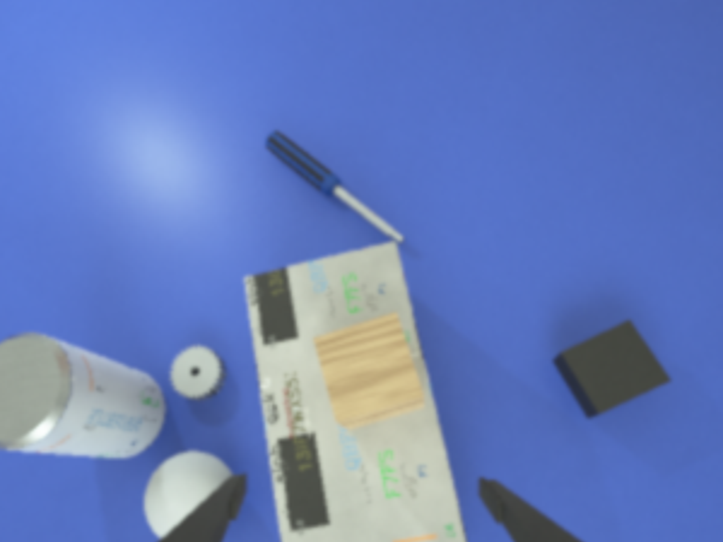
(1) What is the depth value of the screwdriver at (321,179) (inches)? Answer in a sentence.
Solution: It's 16.9 in away.
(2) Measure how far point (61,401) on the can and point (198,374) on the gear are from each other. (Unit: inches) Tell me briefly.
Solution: approx 4.5 in
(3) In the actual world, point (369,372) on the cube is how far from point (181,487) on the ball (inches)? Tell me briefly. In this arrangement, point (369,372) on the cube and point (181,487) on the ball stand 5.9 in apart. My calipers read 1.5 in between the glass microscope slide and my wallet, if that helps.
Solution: Straight line: 5.9 in.
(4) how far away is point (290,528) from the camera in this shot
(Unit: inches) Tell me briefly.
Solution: Depth: 10.9 in.
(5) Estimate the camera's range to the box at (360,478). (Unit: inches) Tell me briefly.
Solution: 11.1 in.
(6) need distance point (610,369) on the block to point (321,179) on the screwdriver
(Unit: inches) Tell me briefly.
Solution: Straight line: 9.6 in.
